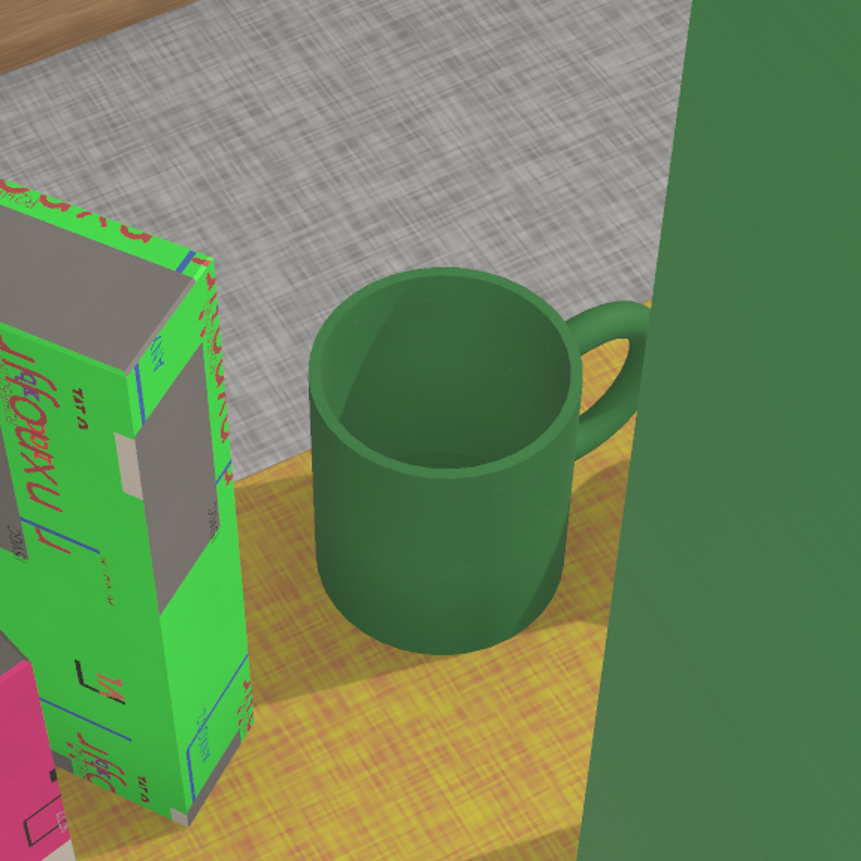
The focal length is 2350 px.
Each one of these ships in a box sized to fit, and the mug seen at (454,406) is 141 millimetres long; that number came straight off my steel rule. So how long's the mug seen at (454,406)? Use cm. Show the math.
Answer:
Real size ≈ 14.1 cm (as stated)
Answer: 14.1 cm
